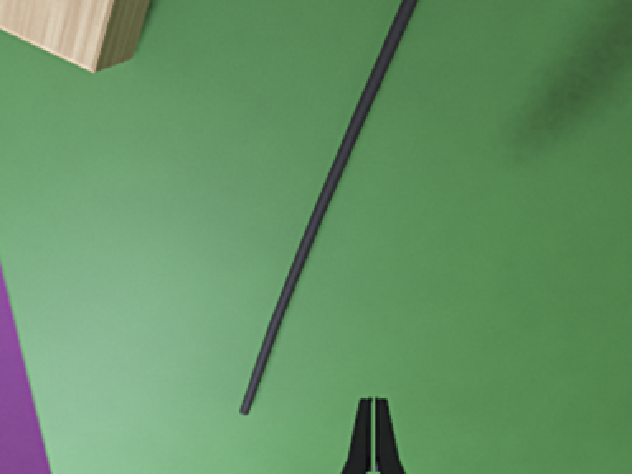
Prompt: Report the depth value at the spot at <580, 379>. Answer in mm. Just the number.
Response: 270

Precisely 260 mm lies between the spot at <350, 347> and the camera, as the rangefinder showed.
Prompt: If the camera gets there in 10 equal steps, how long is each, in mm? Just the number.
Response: 26

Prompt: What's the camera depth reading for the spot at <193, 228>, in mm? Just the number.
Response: 233

